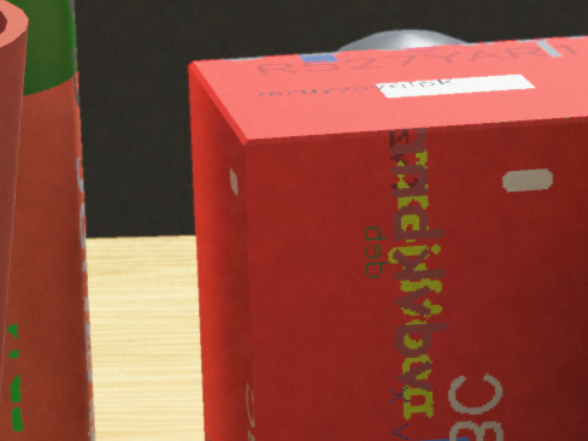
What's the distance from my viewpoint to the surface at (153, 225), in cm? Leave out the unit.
105
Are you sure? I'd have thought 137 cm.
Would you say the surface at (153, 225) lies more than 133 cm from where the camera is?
no
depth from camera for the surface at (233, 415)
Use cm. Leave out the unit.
60
